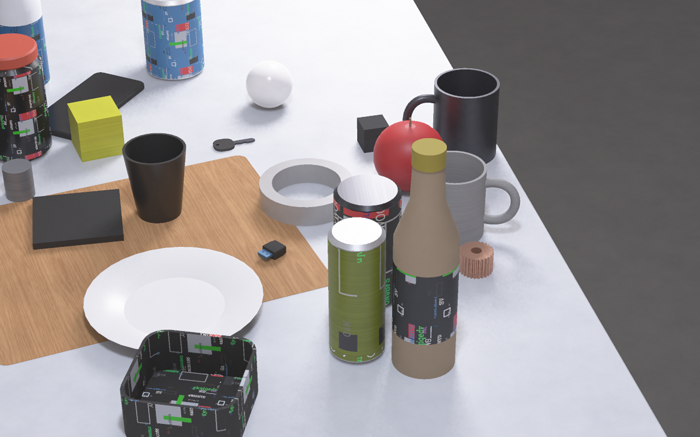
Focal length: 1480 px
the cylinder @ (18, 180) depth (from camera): 1.62 m
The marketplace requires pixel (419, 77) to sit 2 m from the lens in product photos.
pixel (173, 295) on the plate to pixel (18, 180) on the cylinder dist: 0.26 m
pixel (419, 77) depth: 1.88 m
